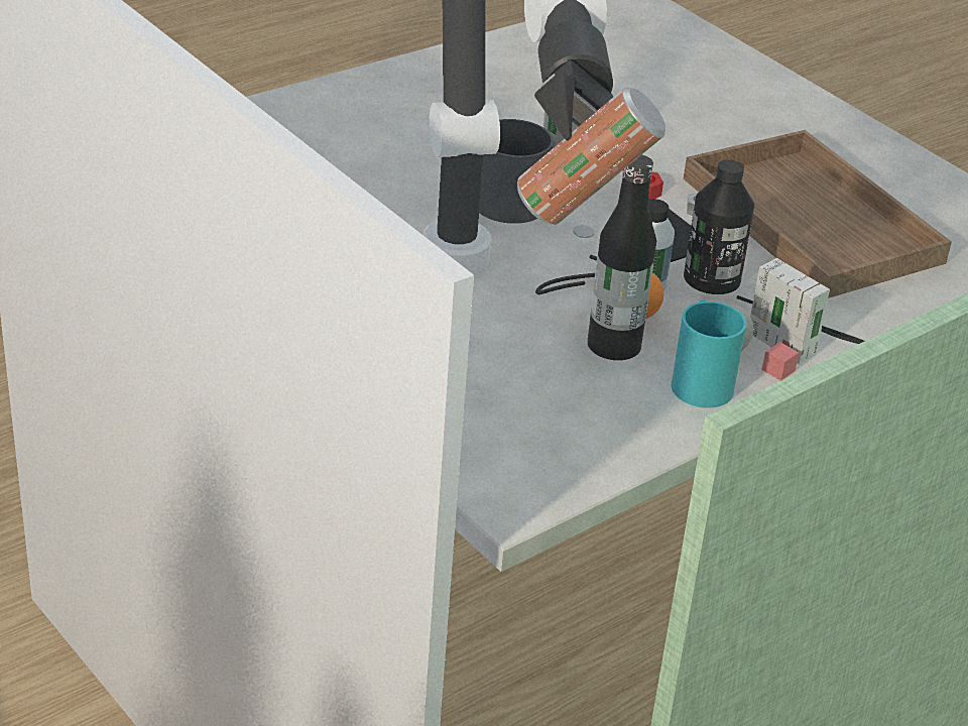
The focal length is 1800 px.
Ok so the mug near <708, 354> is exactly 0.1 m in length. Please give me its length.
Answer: 0.1 m
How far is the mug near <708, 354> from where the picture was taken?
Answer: 1.66 m
